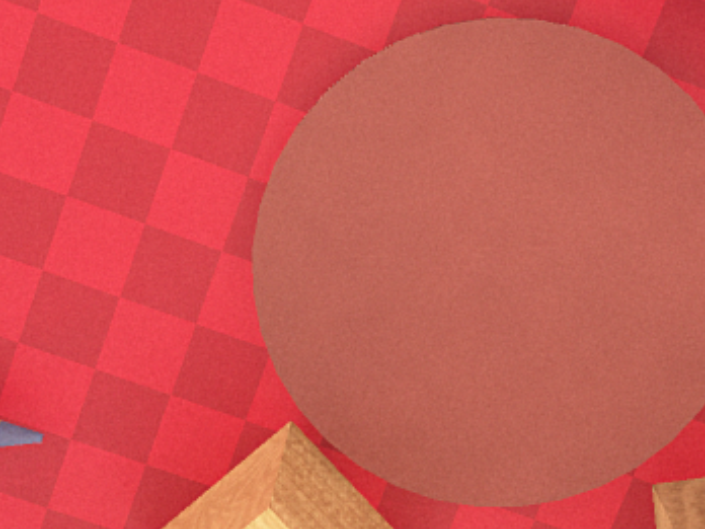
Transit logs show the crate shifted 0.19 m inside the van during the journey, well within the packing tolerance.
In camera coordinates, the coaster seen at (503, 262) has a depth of 0.21 m.
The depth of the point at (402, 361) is 0.22 m.
